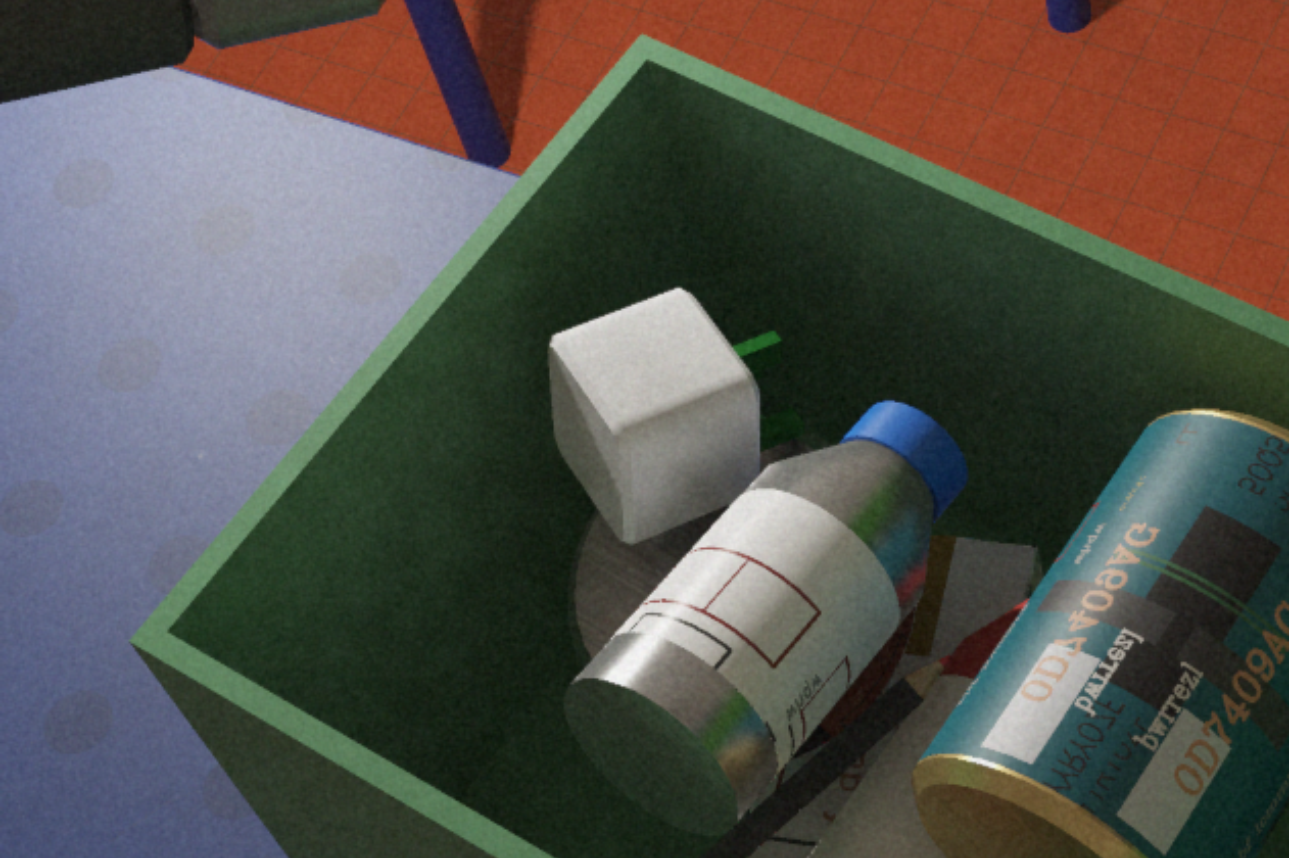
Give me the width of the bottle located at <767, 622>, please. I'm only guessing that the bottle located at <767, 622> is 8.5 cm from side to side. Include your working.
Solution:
Depth: about 65.2 cm
Opposite edges: (700, 541), (858, 673)
Size in the image = sqrt((858 - 700)^2 + (673 - 541)^2) = 206 px
Focal length: about 2860 px
Real size = depth * size in the image / focal length = 65.2 * 206 / 2860 = 4.7 cm
